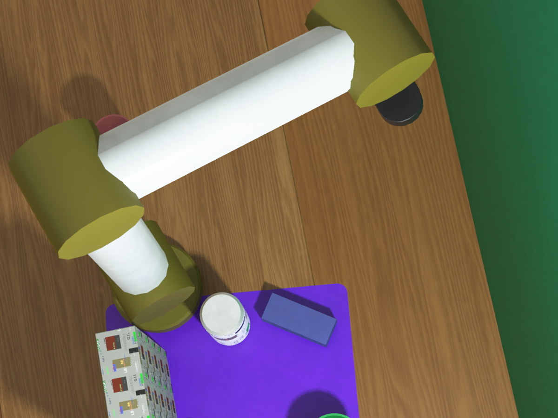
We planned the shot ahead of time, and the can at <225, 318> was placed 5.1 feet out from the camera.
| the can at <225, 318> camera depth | 5.1 feet |
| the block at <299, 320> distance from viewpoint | 5.3 feet |
